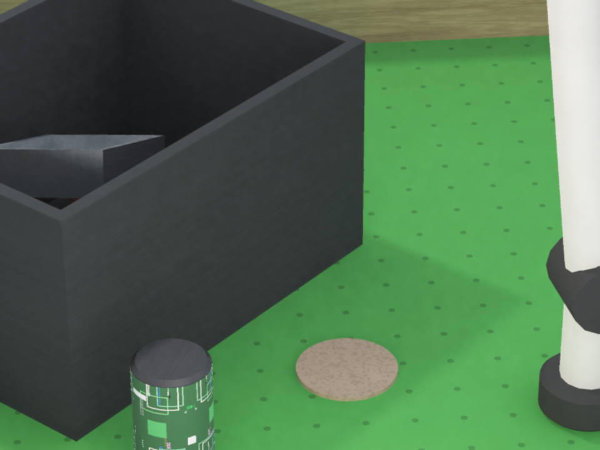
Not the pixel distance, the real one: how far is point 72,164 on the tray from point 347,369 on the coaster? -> 0.3 metres.
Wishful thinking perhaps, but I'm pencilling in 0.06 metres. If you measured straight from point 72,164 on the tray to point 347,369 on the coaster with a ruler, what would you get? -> 0.3 metres.
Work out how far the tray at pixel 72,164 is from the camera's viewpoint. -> 2.04 metres.
